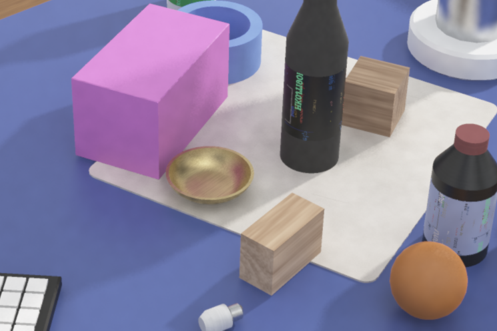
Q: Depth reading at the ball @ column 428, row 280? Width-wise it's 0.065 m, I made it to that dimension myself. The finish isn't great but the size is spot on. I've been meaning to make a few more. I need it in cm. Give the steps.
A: Actual span ≈ 6.5 cm (as stated)
Edges: (389, 280), (467, 280)
Apparent span = 467 - 389 = 78 px
Focal length ≈ 1260 px
Depth = focal length × actual span / apparent span = 1260 × 6.5 / 78 = 105.0 cm
